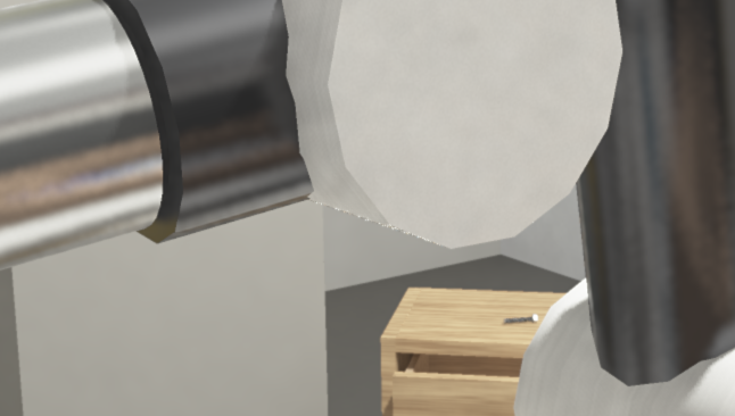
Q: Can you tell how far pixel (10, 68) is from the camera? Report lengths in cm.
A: about 33.1 cm
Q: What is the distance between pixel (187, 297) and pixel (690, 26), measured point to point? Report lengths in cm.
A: about 125.6 cm
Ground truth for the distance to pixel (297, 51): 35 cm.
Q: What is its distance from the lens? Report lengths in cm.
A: 35 cm
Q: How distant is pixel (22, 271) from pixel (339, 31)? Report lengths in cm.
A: about 128.8 cm
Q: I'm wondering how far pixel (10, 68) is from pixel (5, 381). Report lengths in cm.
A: about 138.2 cm
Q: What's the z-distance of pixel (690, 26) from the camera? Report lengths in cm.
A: about 45.4 cm
